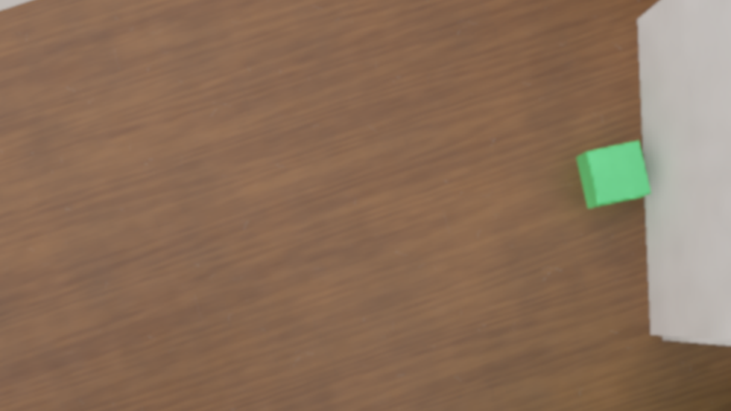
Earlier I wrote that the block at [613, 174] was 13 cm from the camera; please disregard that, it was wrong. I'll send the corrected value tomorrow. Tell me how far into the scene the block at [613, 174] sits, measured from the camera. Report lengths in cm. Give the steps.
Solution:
Real size ≈ 3.8 cm
Opposite edges: (583, 181), (644, 167)
Apparent size = √((644 − 583)² + (181 − 167)²) = 63 px
Focal length ≈ 1480 px
Depth = focal length × real size / apparent size = 1480 × 3.8 / 63 = 89.3 cm
